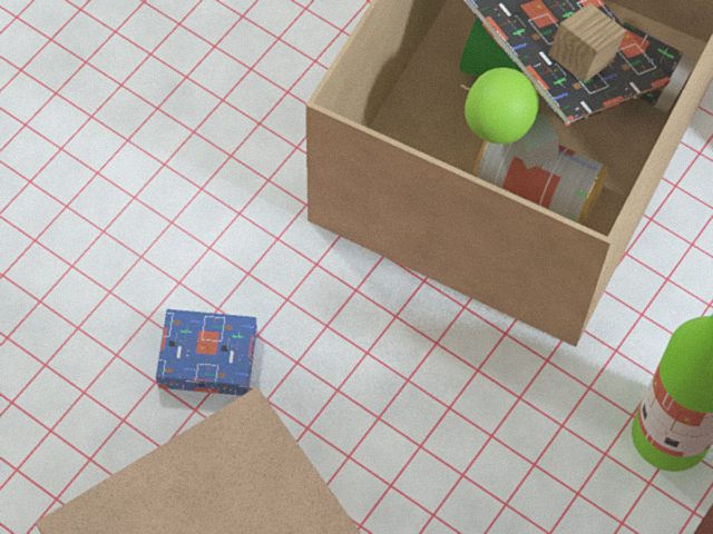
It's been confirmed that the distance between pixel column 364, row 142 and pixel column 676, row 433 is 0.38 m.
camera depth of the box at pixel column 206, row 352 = 1.58 m
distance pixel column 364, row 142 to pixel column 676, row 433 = 0.38 m
